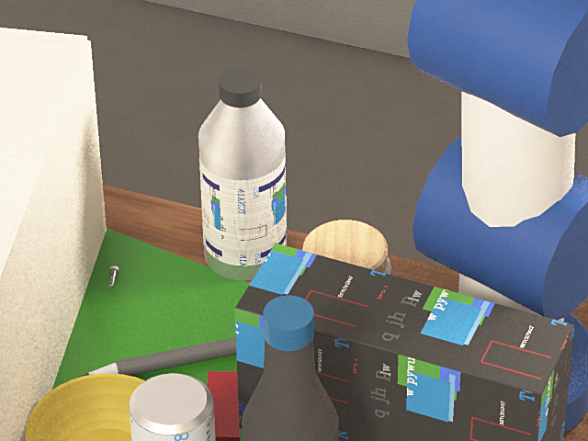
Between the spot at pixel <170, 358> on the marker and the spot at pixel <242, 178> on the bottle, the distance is 0.14 meters.
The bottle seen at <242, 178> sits 1.69 meters from the camera.
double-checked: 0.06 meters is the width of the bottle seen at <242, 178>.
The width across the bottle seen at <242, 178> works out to 0.06 meters.
